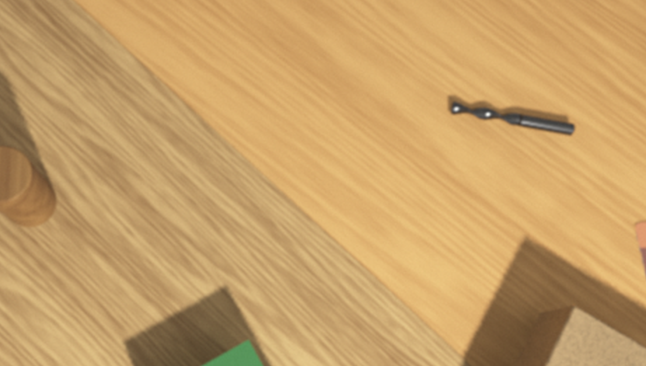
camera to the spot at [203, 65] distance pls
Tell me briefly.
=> Looks like 38.4 centimetres.
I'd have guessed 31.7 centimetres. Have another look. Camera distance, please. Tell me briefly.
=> 38.4 centimetres from the camera.
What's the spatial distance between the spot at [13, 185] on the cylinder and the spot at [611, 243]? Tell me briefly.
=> It comes to 30.6 centimetres.
